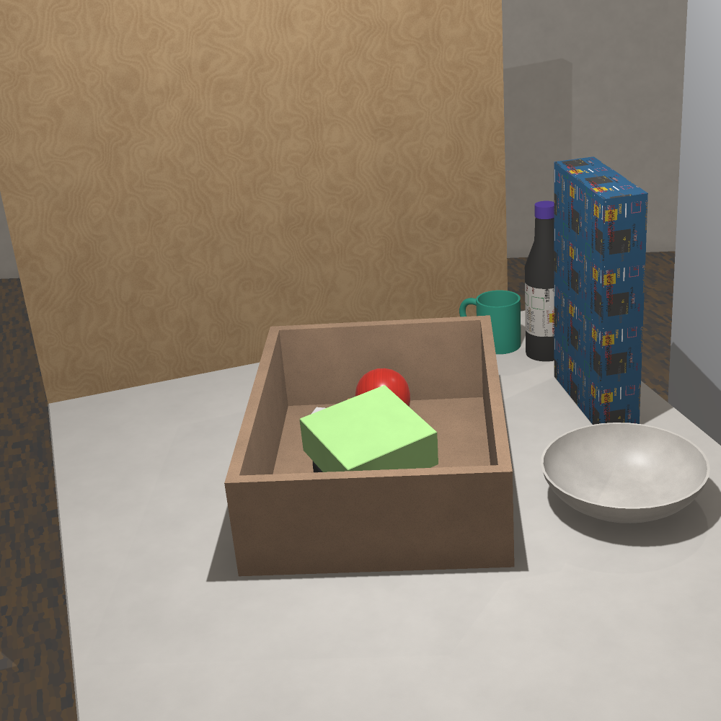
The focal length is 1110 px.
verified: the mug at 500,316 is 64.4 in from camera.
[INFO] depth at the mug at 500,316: 64.4 in.
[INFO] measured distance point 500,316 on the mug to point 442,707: 29.2 in.
